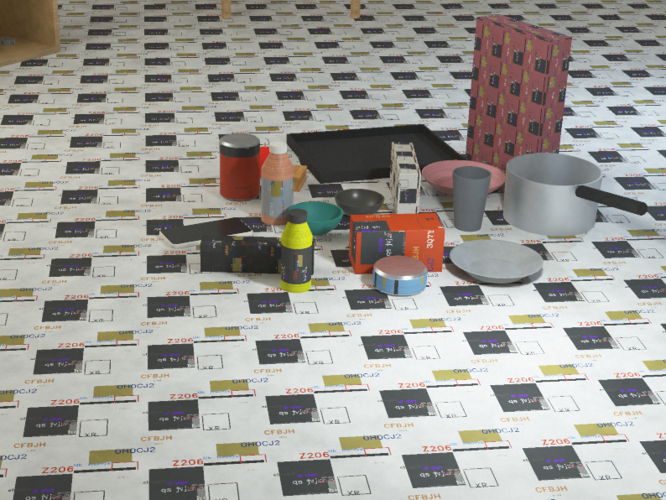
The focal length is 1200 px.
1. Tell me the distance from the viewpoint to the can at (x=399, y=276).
6 feet
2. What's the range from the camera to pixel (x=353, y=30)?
11.1 feet
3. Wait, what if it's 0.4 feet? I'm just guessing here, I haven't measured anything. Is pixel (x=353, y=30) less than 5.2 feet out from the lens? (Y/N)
N
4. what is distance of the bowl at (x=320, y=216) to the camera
6.9 feet
